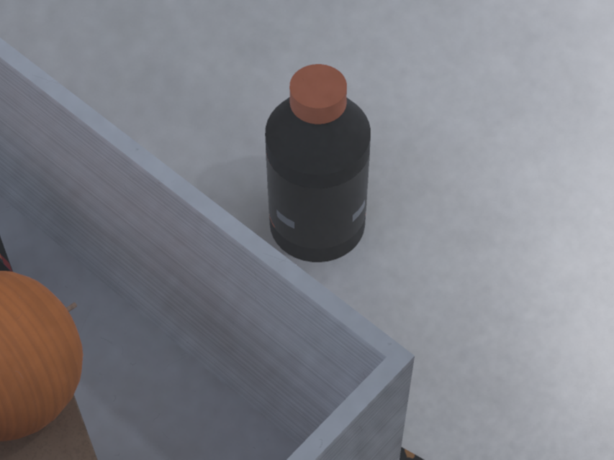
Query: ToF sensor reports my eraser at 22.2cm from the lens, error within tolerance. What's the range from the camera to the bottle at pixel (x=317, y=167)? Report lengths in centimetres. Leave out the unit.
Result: 65.9
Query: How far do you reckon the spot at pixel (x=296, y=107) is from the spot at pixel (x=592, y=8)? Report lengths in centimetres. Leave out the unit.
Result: 29.9
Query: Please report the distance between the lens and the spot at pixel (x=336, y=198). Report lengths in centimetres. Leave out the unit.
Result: 68.1
